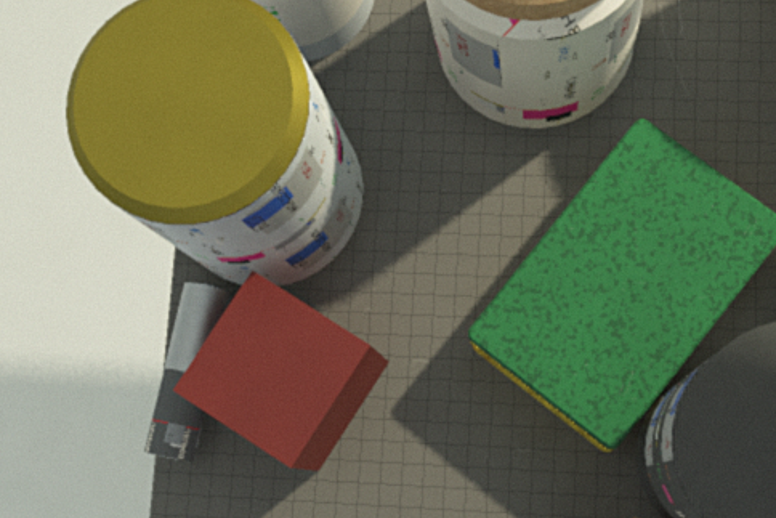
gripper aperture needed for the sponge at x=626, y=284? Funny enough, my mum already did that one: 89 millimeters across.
89 millimeters
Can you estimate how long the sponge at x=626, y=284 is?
139 millimeters
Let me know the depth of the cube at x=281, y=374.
515 millimeters
